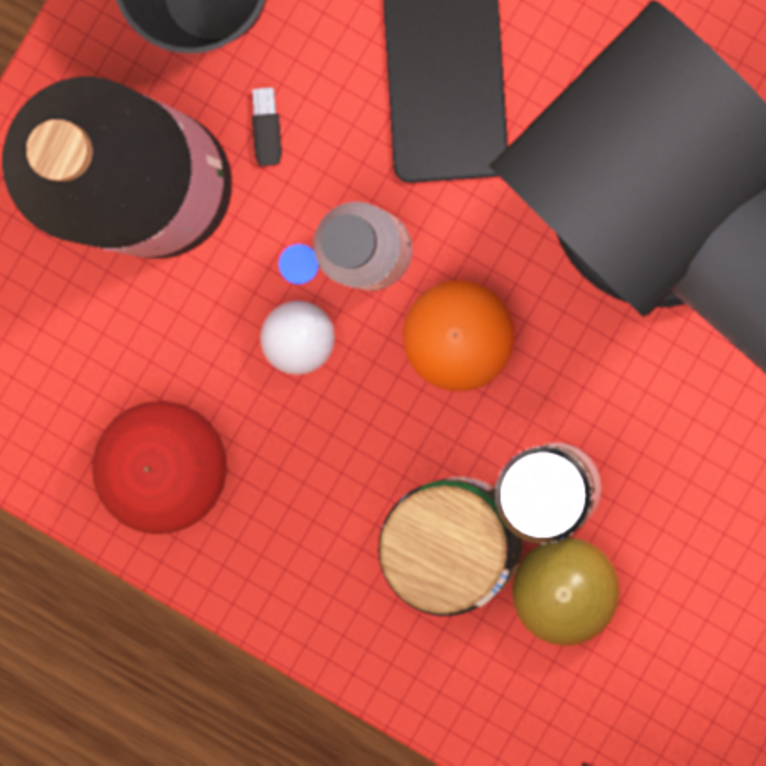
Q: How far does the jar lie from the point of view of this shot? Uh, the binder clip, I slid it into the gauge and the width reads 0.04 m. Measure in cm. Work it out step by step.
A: Actual size ≈ 7.0 cm
Endpoints: (388, 580), (499, 519)
Size in the image = √((499 - 388)² + (580 - 519)²) = 127 px
Focal length ≈ 3580 px
Depth = focal length × actual size / size in the image = 3580 × 7.0 / 127 = 197.3 cm
